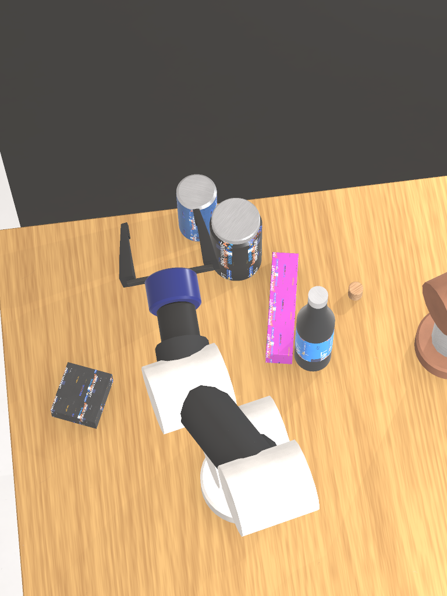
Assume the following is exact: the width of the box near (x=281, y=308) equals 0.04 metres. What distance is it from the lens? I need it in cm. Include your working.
True span ≈ 4.0 cm (given)
Opposite edges: (269, 307), (294, 308)
Span in pixels = √((294 − 269)² + (308 − 307)²) = 25 px
Focal length ≈ 1650 px
Depth = focal length × true span ÷ span in pixels = 1650 × 4.0 ÷ 25 = 264.0 cm
